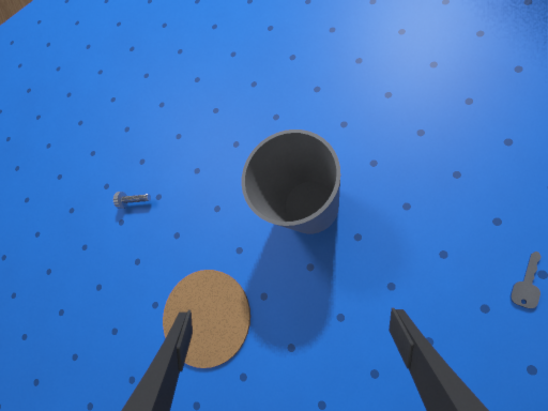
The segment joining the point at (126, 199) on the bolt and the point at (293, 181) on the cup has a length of 7 inches.
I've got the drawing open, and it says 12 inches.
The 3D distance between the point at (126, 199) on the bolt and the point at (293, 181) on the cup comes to 12 inches.
